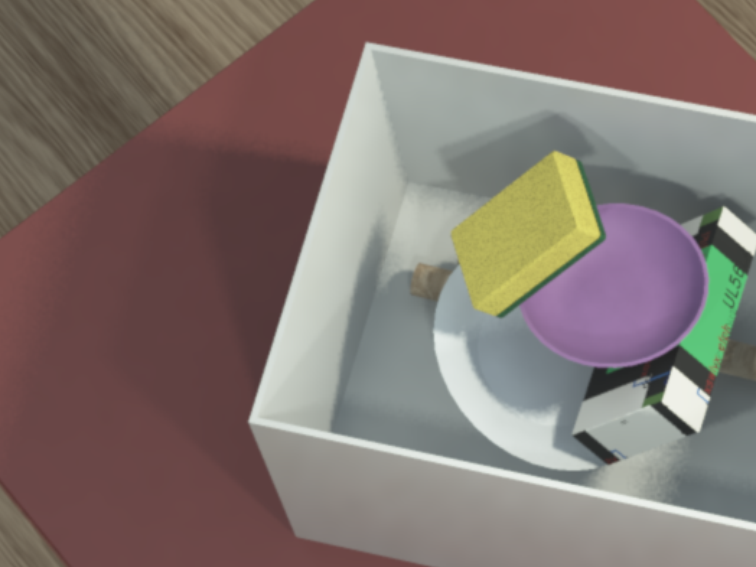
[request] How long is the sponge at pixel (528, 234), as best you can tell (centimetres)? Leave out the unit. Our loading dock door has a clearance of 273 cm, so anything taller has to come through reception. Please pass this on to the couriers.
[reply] 11
